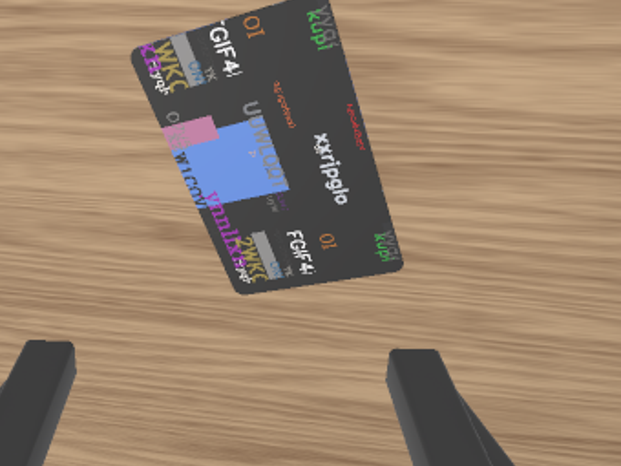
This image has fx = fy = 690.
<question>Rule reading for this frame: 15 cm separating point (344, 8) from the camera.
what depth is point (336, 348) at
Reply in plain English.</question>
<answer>The camera is separated from point (336, 348) by 20.9 cm.</answer>
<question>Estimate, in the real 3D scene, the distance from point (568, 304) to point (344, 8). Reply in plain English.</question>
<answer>The distance from point (568, 304) to point (344, 8) is 9.8 cm.</answer>
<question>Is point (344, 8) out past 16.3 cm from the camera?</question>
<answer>no</answer>
